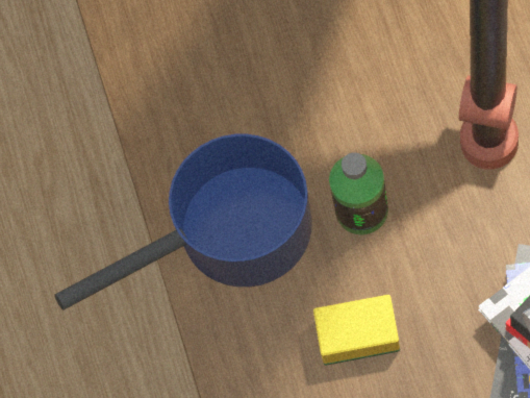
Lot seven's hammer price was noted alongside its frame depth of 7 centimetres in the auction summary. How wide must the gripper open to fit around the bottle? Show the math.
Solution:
Depth: about 273.0 cm
Opposite edges: (333, 197), (384, 189)
Size in the image = sqrt((384 - 333)^2 + (197 - 189)^2) = 52 px
Focal length: about 2230 px
Physical size = depth * size in the image / focal length = 273.0 * 52 / 2230 = 6.4 cm
